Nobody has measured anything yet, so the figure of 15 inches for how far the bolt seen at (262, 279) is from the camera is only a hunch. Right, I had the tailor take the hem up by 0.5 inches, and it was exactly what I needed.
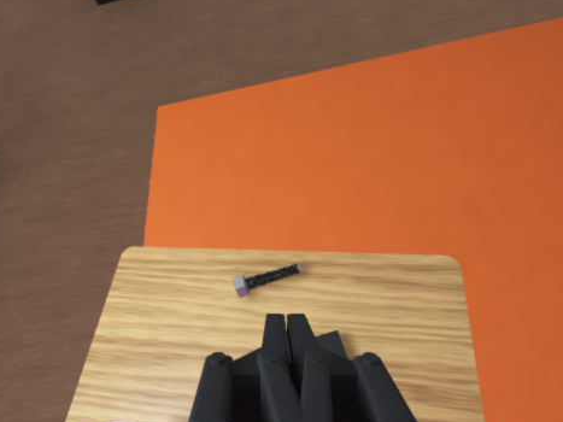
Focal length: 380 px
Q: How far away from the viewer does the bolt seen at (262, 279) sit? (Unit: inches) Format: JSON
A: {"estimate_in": 17.9}
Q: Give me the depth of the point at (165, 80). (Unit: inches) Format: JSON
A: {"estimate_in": 77}
